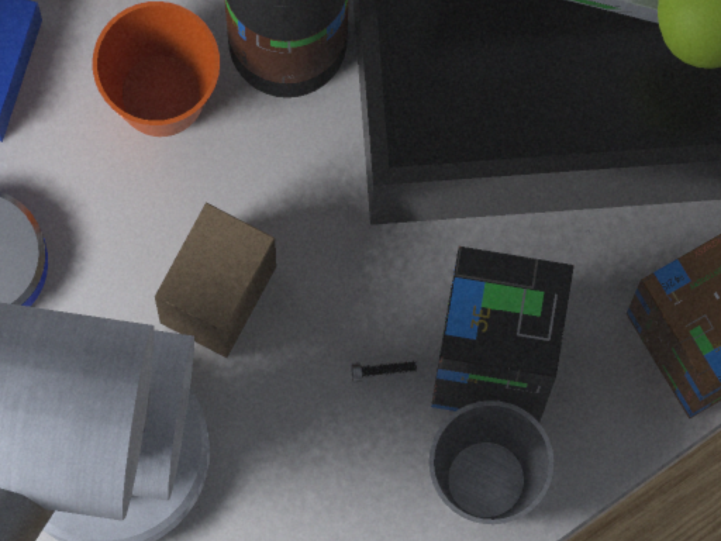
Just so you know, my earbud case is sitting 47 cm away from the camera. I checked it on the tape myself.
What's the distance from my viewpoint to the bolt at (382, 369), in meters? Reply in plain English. Looks like 2.56 m.
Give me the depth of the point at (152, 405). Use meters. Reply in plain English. Looks like 2.32 m.
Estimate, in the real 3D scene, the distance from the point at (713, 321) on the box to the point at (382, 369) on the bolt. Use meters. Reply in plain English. Looks like 0.23 m.
